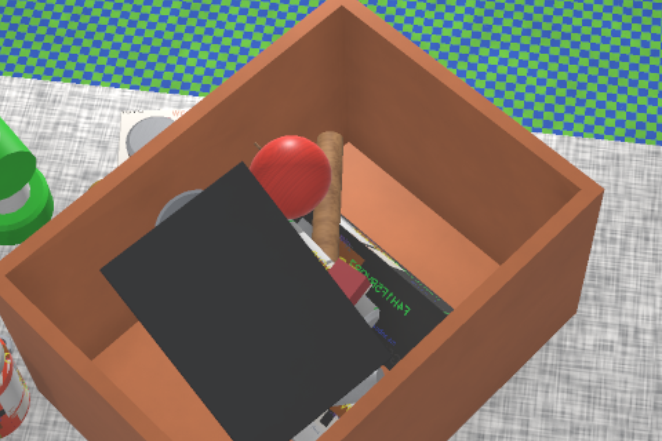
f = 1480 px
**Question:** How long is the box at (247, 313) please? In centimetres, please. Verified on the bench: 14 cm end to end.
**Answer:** 14 centimetres.

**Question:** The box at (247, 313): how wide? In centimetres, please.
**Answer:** 10 centimetres

